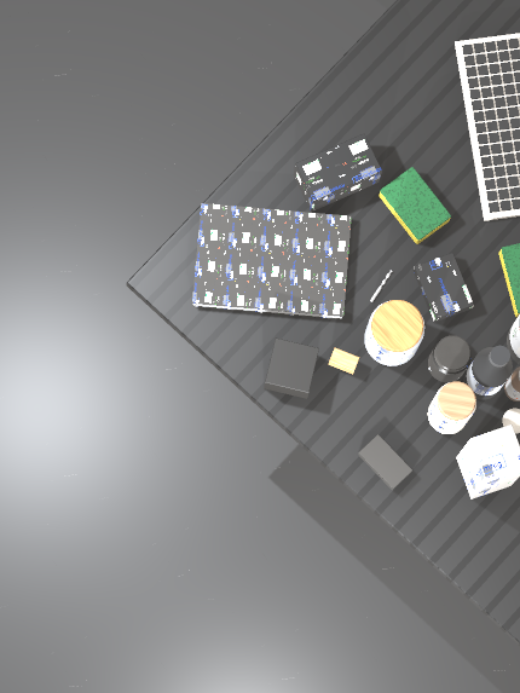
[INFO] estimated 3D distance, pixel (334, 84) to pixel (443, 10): 0.22 m.
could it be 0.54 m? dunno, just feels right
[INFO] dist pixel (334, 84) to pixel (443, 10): 0.22 m.
